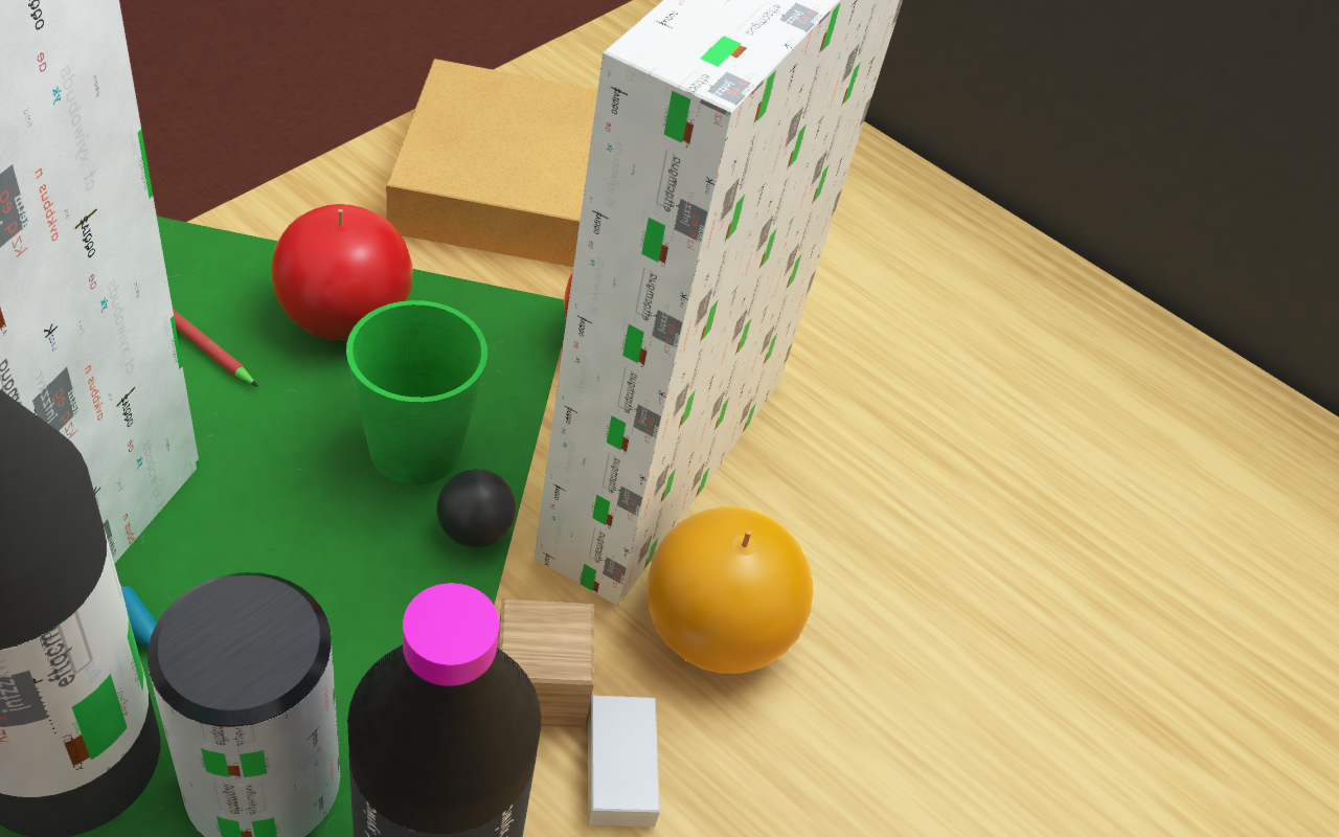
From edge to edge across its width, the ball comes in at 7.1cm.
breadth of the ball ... 7.1cm
